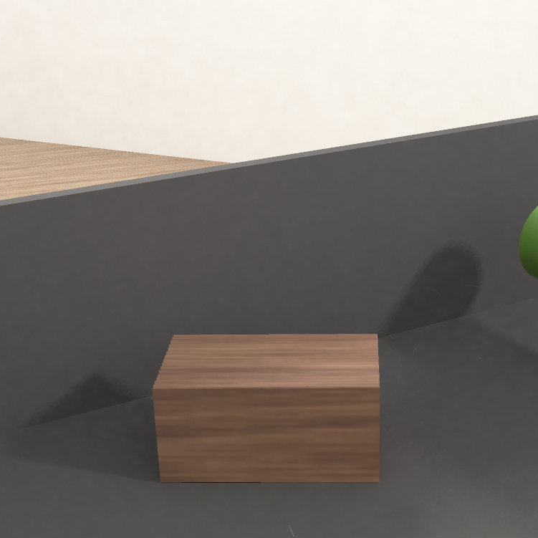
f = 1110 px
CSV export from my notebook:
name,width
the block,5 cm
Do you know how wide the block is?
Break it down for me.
Real span ≈ 5.0 cm (your figure)
There's nothing to calculate: the width is 5.0 cm.
